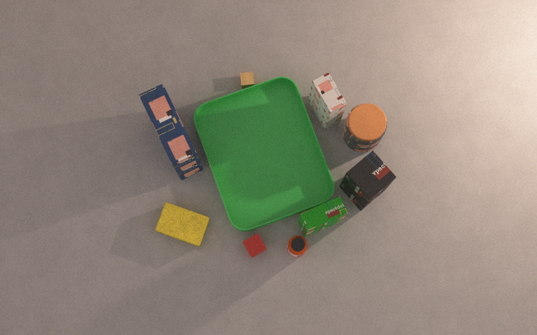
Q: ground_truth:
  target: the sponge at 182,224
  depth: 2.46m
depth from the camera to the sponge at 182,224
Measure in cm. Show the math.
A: Distance = 246.0 cm (from the question)
There's nothing to calculate: the depth is 246.0 cm.
